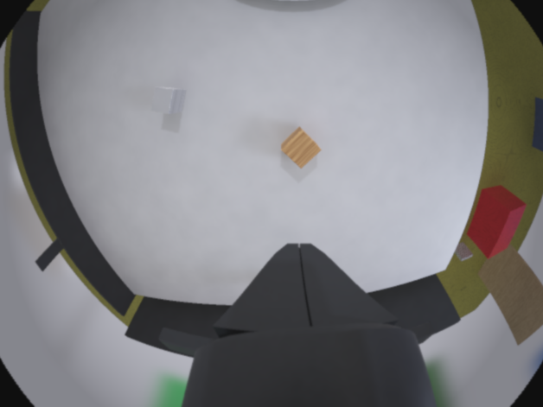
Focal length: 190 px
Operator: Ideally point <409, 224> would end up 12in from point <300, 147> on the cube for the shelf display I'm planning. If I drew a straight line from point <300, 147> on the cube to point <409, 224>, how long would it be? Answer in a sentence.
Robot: Measured point to point, point <300, 147> on the cube and point <409, 224> are 12.3in apart.
